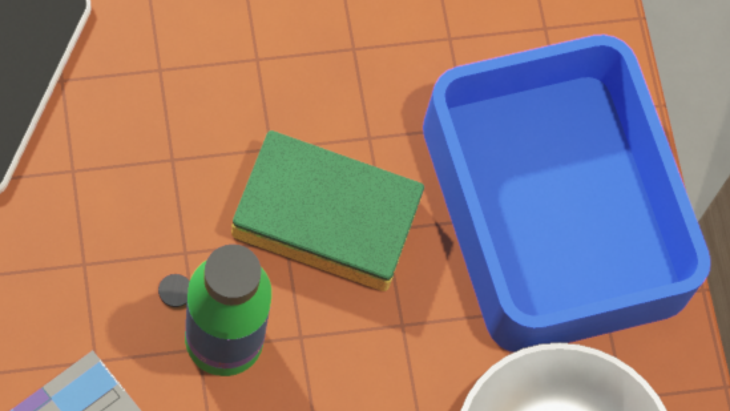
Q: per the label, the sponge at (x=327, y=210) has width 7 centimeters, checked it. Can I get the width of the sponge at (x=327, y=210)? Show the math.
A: True span: about 7.0 cm (as stated)
Answer: 7.0 cm
